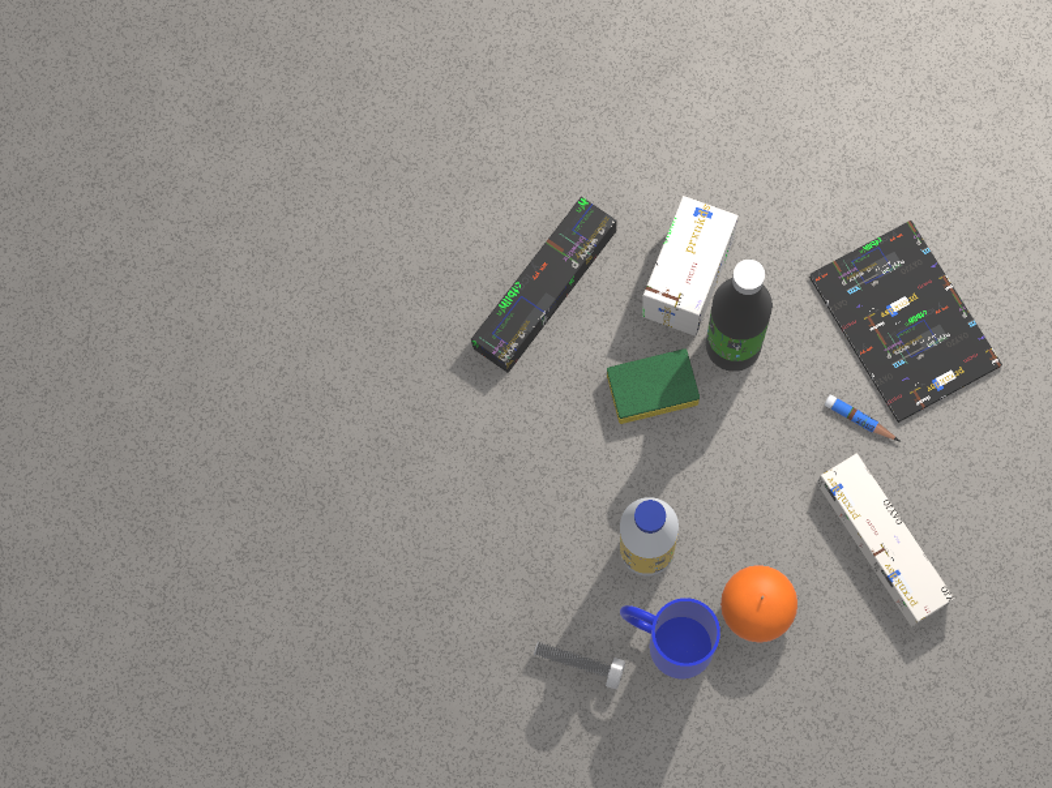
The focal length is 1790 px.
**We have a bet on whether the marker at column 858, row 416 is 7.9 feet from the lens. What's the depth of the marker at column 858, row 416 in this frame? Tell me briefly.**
About 6.2 feet.

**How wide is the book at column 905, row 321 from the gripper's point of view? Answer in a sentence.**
I'd estimate 0.4 feet.

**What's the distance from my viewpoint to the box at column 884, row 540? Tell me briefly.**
Close to 6 feet.

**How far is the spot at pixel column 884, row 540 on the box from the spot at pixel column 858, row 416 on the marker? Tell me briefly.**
0.5 feet

